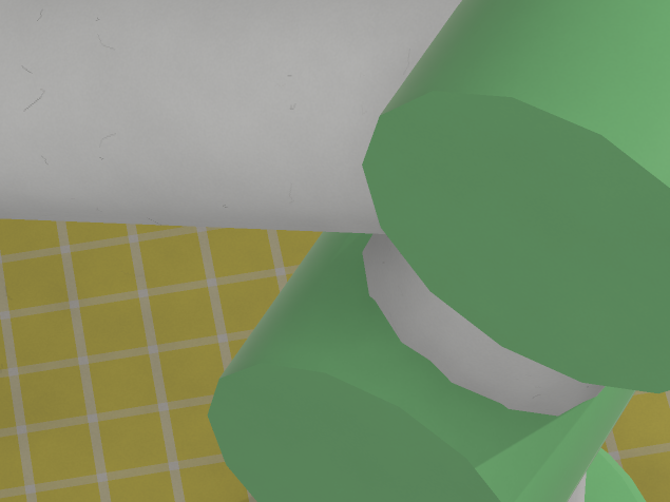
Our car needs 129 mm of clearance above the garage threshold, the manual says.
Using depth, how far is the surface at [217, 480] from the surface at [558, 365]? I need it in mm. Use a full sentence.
A straight line from the surface at [217, 480] to the surface at [558, 365] would be 319 mm long.
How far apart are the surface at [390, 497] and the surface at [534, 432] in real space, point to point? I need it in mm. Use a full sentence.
The vector from the surface at [390, 497] to the surface at [534, 432] has a length of 50 mm.
